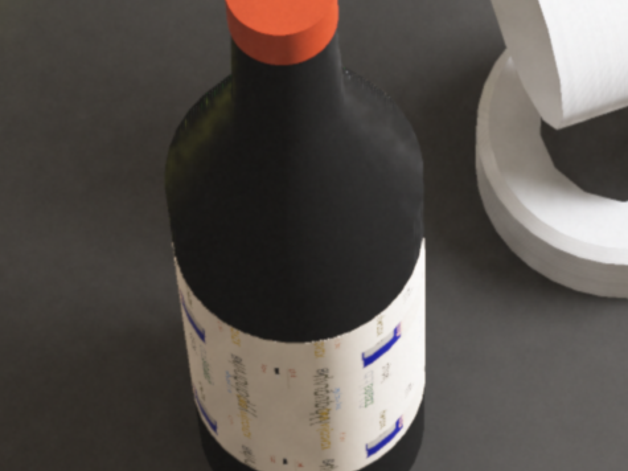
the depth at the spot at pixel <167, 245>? 135.2 centimetres
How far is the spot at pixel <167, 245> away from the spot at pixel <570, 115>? 19.3 centimetres
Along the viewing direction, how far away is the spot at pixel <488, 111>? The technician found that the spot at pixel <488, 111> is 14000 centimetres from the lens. About 133.1 centimetres, going by the photo. Is 14000 centimetres a typo?
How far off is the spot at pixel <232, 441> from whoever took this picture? 126.3 centimetres
